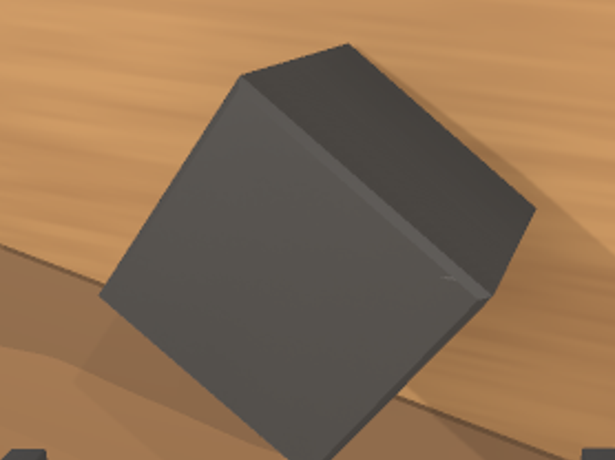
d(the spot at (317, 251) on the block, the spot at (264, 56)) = 2.7 inches
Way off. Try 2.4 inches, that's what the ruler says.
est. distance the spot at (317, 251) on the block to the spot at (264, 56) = 2.4 inches
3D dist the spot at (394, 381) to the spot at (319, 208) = 1.1 inches
